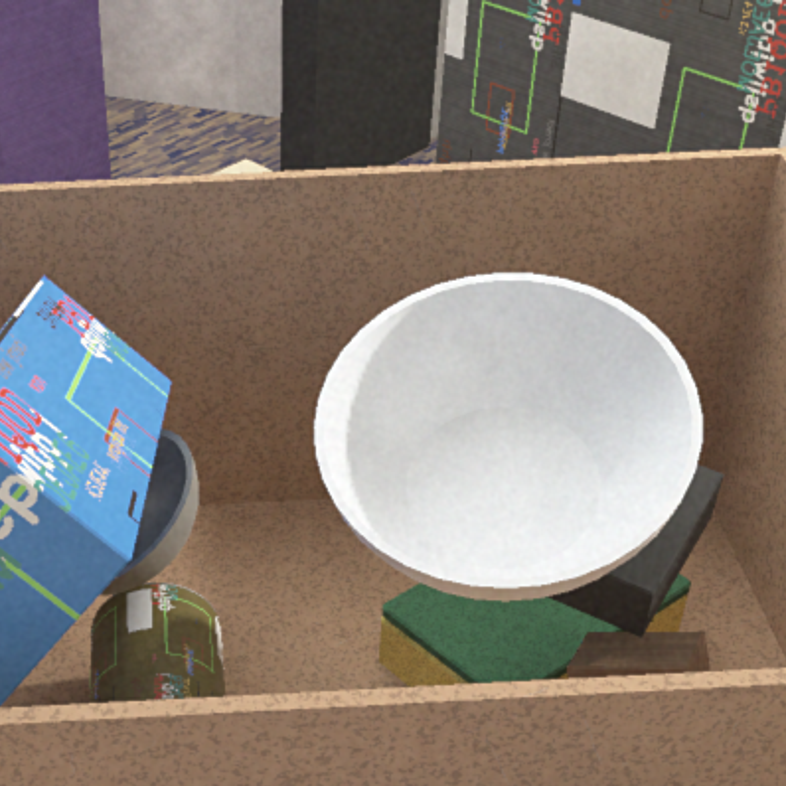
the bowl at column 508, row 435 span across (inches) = 4.8
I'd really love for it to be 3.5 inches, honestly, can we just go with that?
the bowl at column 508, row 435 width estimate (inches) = 4.8
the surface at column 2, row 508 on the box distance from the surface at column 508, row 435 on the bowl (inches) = 8
